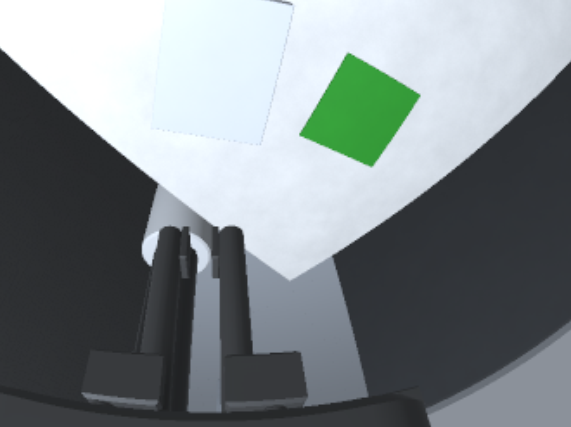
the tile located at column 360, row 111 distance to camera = 36.8 centimetres
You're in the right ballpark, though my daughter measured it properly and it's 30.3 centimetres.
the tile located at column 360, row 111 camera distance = 30.3 centimetres
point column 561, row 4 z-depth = 25.8 centimetres
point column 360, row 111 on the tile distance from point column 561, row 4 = 25.8 centimetres
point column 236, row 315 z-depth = 8.2 centimetres
